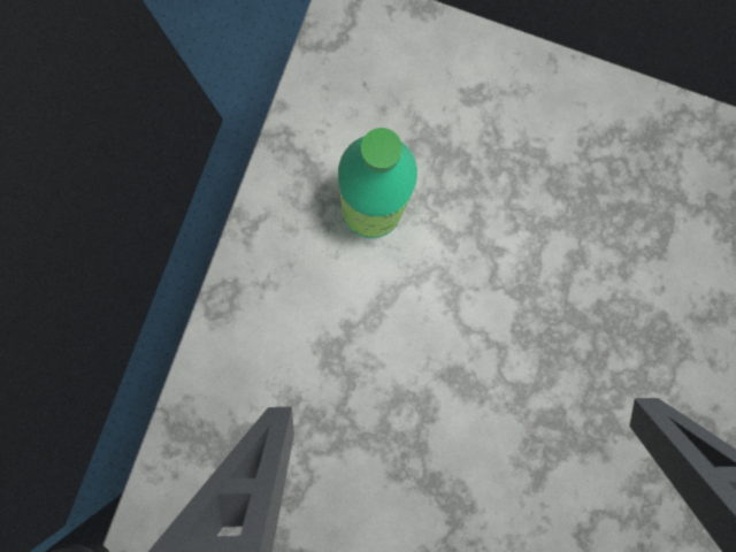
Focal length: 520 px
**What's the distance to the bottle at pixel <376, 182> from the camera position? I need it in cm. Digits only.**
40.8

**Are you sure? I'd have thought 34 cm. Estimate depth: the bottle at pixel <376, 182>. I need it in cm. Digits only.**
40.8

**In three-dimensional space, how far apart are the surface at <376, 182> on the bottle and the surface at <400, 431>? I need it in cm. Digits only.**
30

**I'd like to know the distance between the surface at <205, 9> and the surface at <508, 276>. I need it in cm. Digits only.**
132.3

